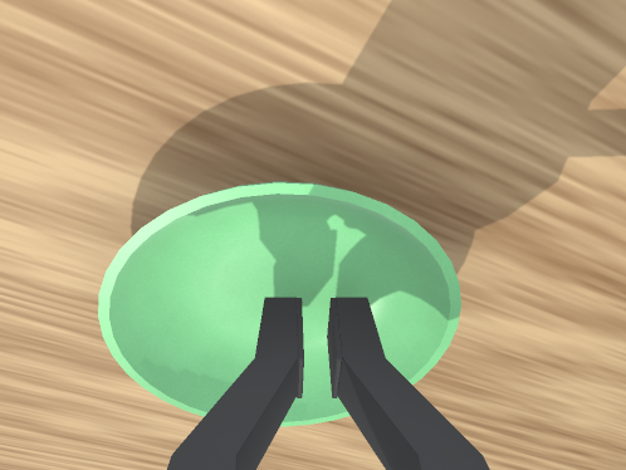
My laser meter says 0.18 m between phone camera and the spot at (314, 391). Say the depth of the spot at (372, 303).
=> 0.166 m
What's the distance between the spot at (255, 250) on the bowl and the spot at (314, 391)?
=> 0.062 m
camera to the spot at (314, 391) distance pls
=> 0.18 m
